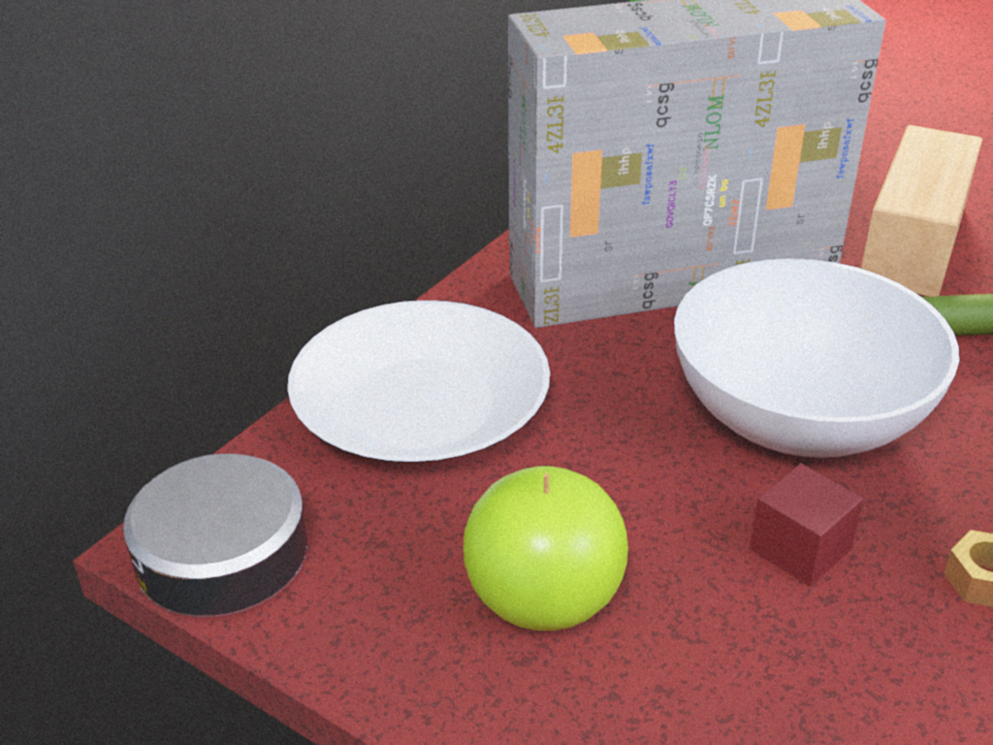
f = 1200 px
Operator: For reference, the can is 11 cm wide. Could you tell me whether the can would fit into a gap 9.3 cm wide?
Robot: no
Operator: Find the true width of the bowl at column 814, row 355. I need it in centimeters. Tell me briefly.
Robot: 19.8 cm wide.
